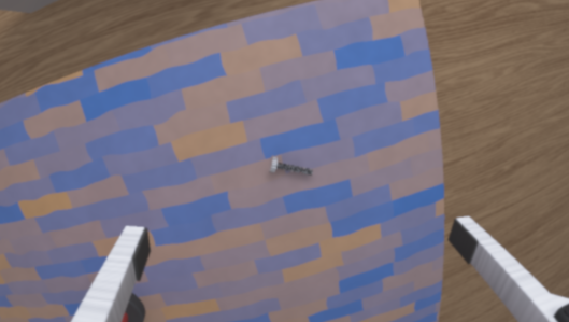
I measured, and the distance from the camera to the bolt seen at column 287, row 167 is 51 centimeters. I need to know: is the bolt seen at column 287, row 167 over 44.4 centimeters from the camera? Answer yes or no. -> Yes.
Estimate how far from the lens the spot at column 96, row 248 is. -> 52.8 centimeters.
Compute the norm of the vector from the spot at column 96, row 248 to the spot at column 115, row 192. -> 12.4 centimeters.
